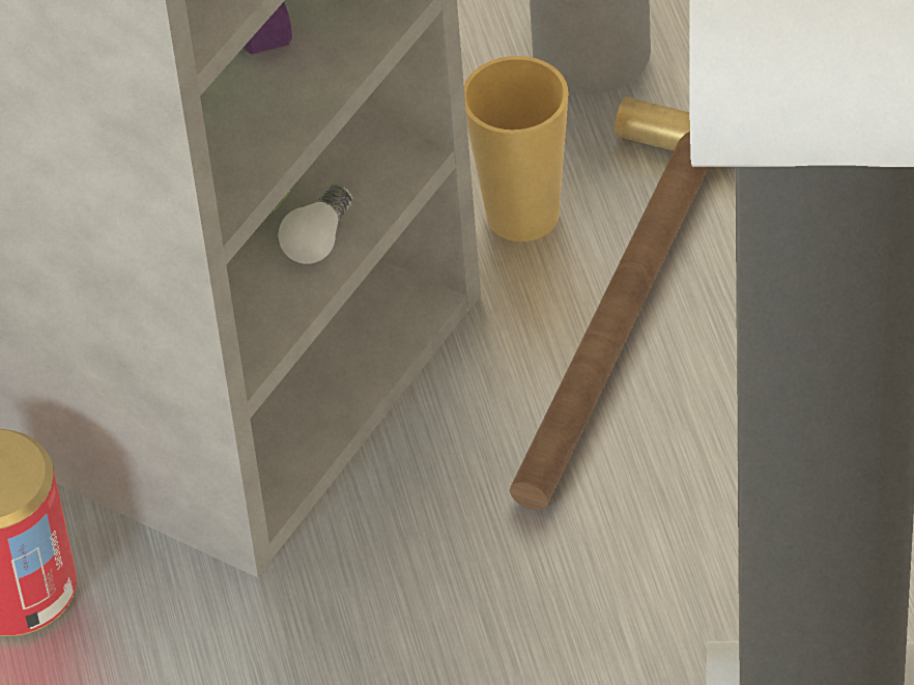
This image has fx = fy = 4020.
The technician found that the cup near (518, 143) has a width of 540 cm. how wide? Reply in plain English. Roughly 6 cm. The 540 cm figure must have the wrong number or unit.
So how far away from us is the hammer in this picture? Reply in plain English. Maybe 248 cm.
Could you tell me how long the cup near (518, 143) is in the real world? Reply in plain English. About 12 cm.
